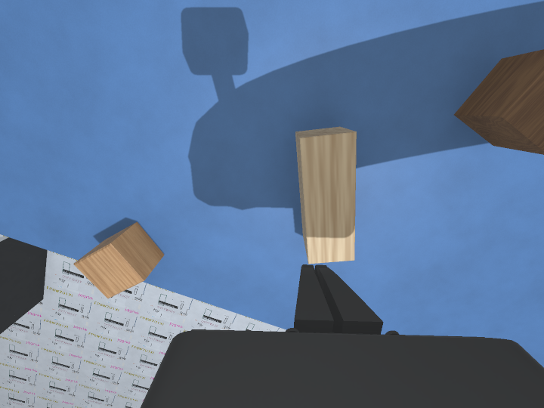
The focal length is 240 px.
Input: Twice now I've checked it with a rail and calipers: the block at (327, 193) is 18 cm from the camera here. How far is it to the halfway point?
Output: 9 cm
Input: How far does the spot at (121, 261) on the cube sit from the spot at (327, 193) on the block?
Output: 18.4 cm
